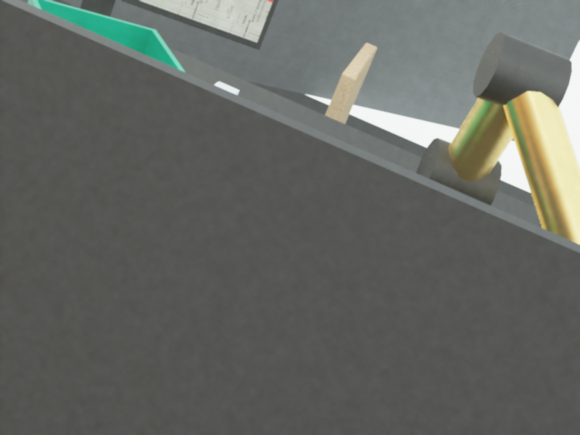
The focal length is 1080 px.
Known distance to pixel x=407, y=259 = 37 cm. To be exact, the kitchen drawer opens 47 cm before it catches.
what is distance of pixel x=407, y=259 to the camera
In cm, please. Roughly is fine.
37 cm.
